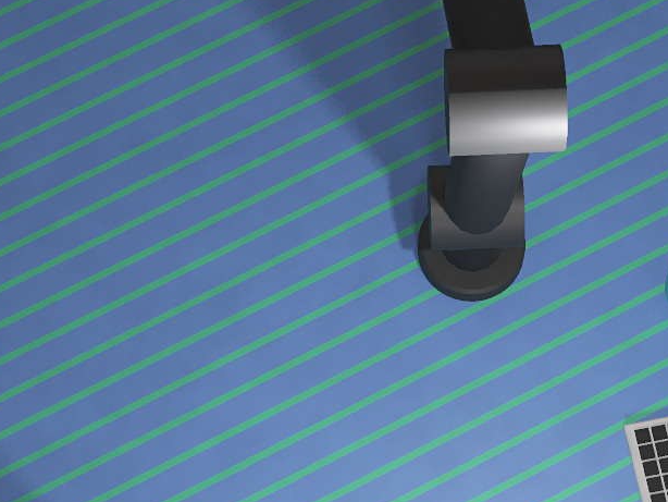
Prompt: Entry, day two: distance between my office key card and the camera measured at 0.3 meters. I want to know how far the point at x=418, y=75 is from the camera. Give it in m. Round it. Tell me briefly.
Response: 3 meters from the camera.

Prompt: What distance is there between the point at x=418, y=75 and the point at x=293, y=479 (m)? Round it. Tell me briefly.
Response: Estimated: 0.5 meters.

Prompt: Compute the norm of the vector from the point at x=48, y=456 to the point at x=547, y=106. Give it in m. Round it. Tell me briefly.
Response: Around 0.9 meters.

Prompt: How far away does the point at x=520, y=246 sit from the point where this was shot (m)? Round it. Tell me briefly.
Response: About 2.8 meters from the camera.

